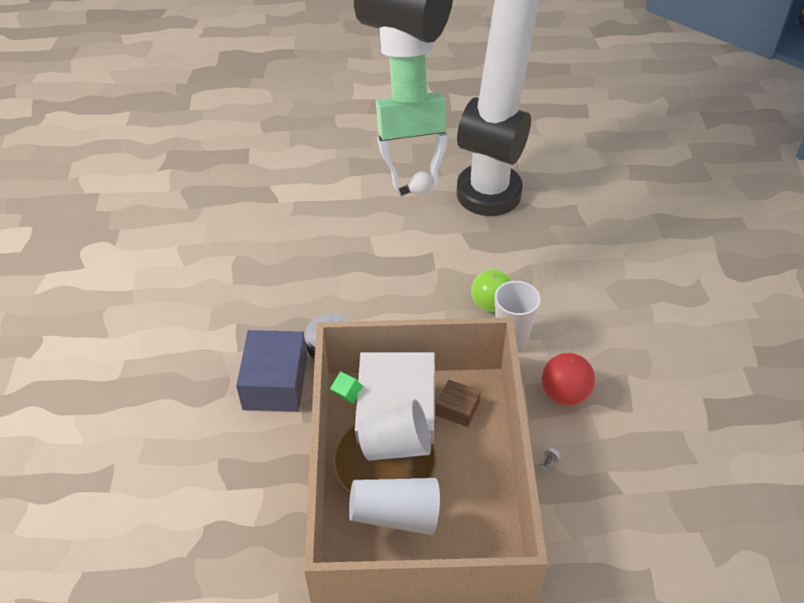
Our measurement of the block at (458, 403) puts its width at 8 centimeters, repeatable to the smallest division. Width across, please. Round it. 8 centimeters
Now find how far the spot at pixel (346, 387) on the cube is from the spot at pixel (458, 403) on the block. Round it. Roughly 25 centimeters
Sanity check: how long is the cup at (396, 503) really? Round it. Roughly 16 centimeters
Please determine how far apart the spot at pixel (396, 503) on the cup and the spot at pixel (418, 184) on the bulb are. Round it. Roughly 64 centimeters
